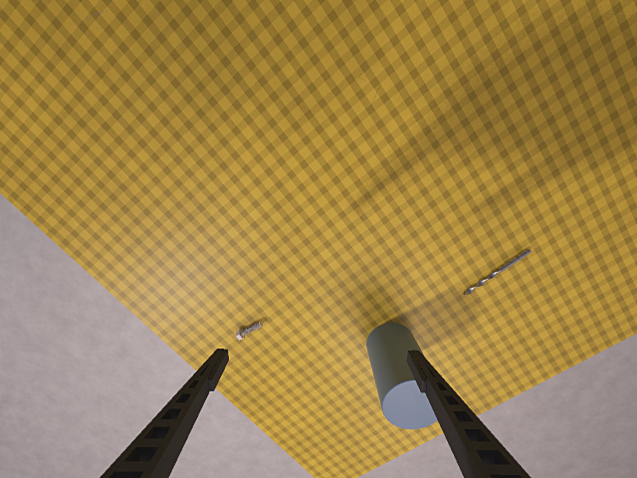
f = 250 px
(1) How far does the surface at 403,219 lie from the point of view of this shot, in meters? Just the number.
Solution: 0.235
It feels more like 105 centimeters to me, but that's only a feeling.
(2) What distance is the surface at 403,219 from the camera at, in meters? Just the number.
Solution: 0.235
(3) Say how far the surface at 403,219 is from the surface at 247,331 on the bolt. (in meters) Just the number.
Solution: 0.191
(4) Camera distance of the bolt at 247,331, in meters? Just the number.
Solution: 0.261
